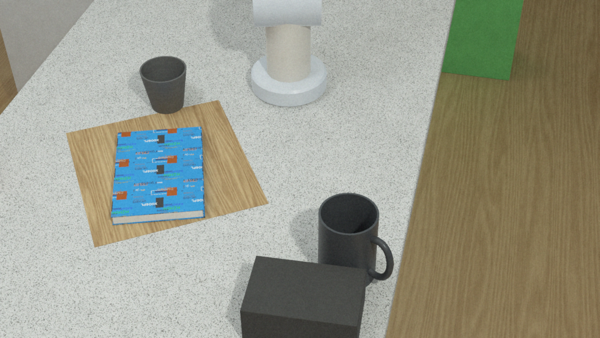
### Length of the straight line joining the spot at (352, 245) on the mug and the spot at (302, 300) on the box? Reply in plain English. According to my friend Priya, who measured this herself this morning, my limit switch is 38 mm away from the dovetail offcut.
It comes to 98 mm.

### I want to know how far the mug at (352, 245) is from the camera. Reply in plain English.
Its depth is about 1146 mm.

